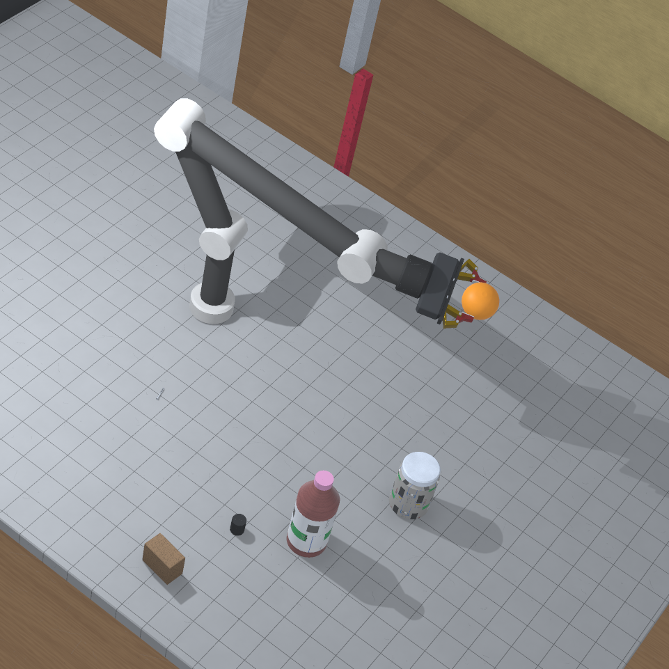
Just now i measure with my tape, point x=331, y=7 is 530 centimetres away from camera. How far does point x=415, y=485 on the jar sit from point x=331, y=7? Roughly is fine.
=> roughly 295 centimetres
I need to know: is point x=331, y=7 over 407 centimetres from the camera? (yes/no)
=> yes
